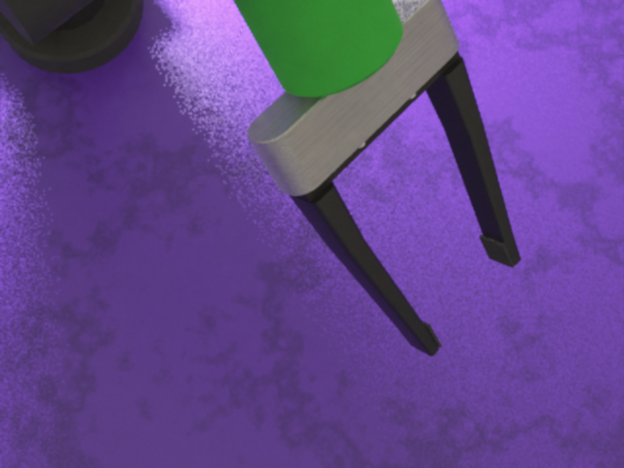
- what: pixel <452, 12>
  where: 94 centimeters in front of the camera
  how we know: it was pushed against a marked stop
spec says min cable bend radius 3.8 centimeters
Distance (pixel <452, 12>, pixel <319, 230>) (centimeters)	55.7
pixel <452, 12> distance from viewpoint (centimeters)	94
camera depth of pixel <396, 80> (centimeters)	42.3
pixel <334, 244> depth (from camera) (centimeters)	44.2
